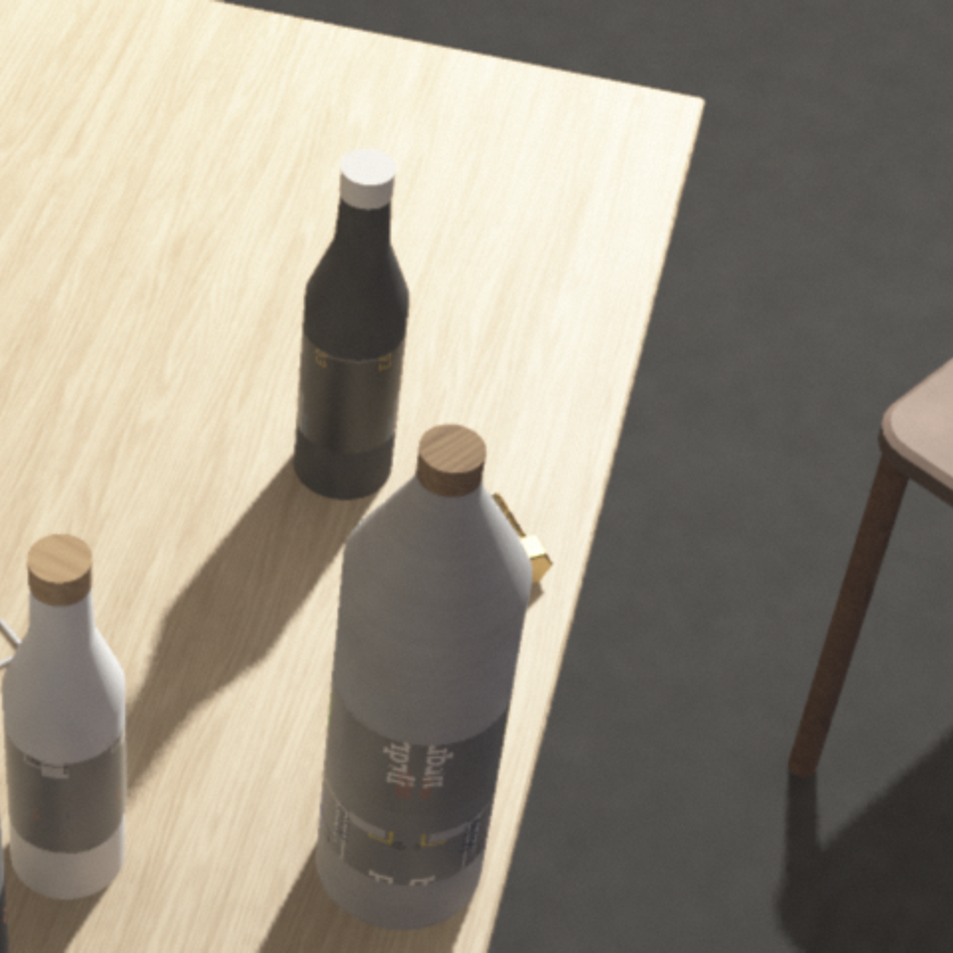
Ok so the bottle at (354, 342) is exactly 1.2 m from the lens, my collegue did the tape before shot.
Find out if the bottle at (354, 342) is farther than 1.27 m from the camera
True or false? false
